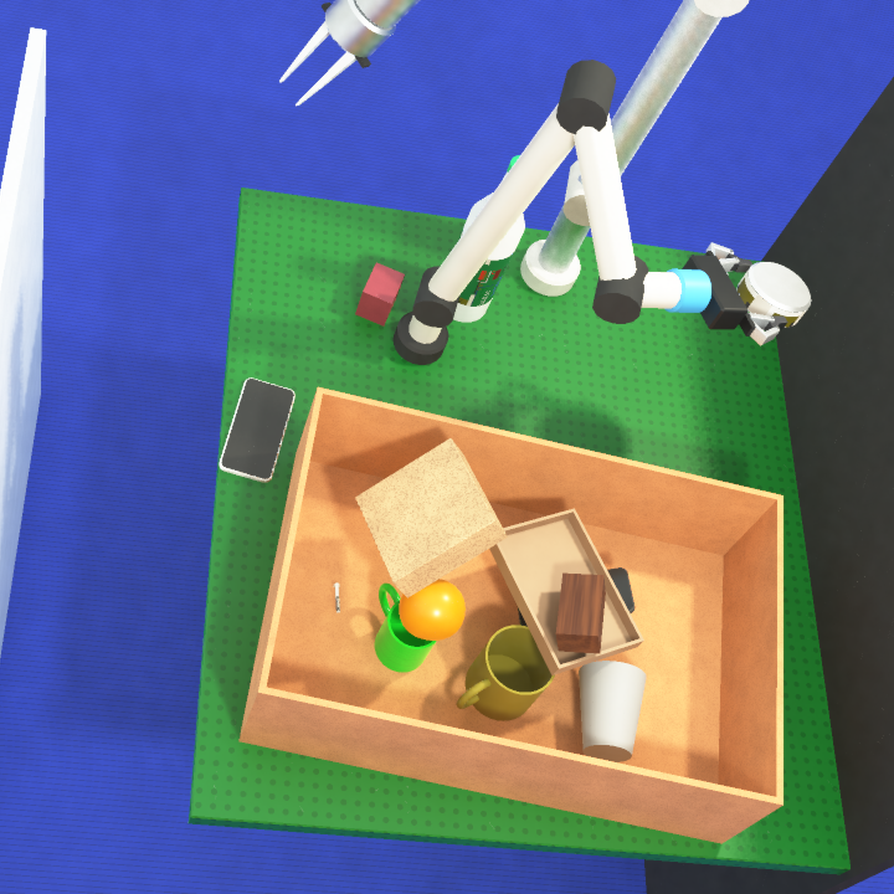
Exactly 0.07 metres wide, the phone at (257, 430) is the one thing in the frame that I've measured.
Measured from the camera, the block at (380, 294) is 2.07 metres away.
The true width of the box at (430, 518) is 0.14 metres.
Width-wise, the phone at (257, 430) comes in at 0.07 metres.
